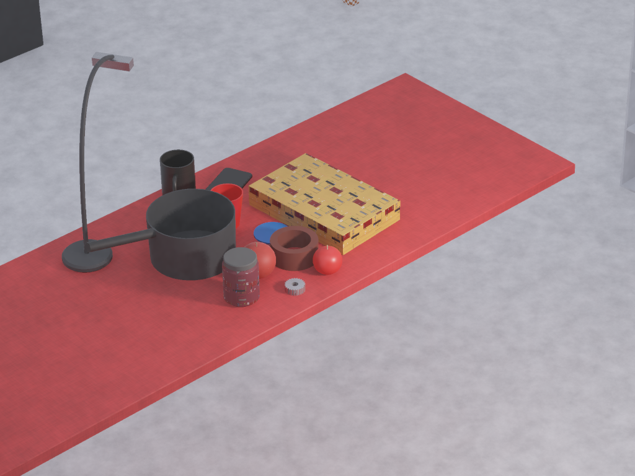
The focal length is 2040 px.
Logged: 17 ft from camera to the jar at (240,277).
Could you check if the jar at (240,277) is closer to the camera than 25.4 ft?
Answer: yes
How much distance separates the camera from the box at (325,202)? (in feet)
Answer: 18.1 ft.
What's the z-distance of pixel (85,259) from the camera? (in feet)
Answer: 17.7 ft.
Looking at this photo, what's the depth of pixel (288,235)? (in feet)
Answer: The depth is 17.8 ft.
